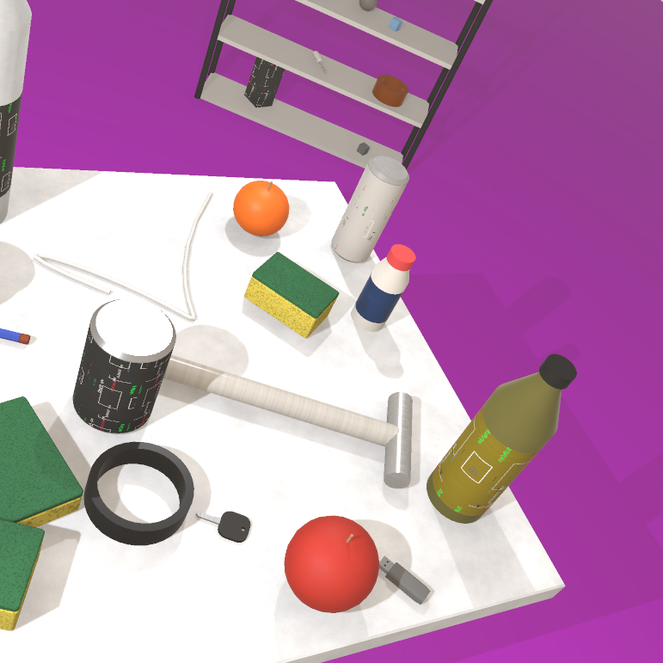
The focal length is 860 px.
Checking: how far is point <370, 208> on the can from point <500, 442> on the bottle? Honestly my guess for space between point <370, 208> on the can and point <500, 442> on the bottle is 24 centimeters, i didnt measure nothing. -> About 37.1 centimeters.
